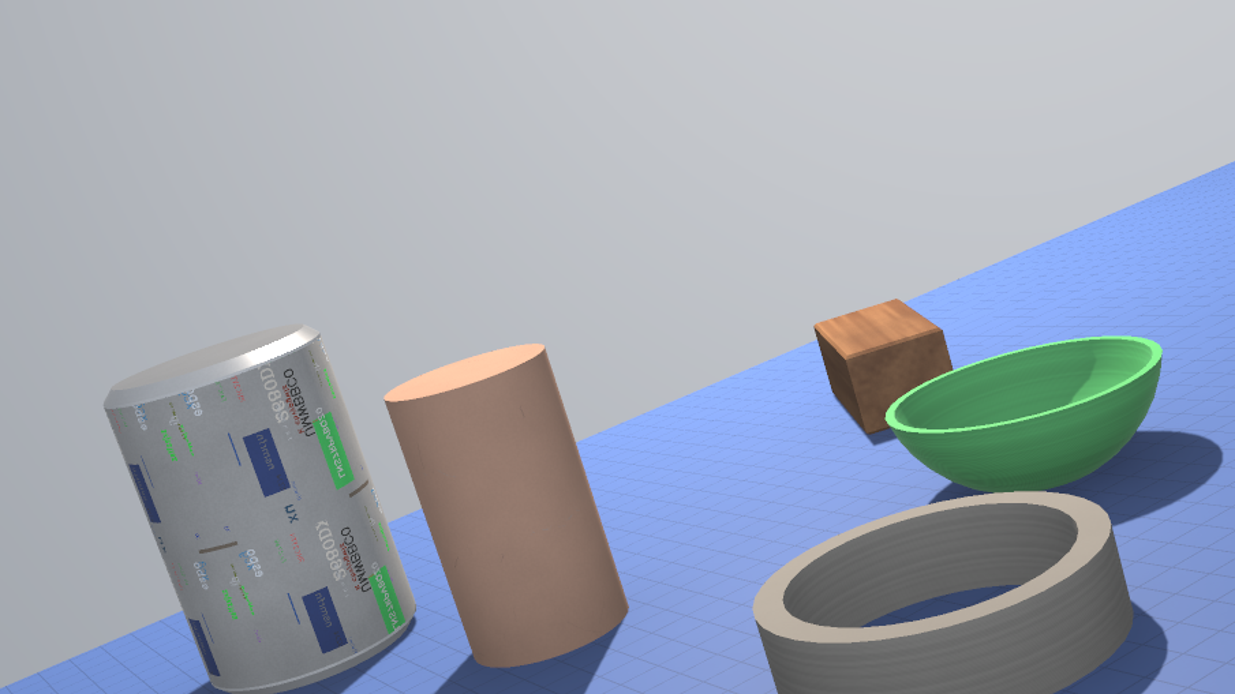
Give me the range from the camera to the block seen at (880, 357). 64.1 cm.
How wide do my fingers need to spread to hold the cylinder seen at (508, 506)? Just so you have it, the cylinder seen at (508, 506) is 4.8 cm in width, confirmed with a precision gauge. 4.8 cm.
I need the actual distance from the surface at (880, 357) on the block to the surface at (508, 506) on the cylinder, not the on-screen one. 19.1 cm.
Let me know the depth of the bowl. 55.6 cm.
